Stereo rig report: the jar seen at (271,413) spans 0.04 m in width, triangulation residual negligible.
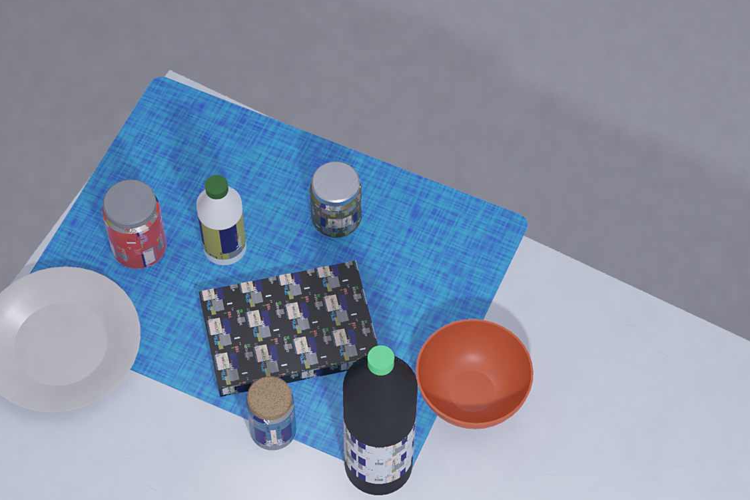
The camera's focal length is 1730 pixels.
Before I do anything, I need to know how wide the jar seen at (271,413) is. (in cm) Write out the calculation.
Real size = 4.0 cm (given)
There's nothing to calculate: the width is 4.0 cm.
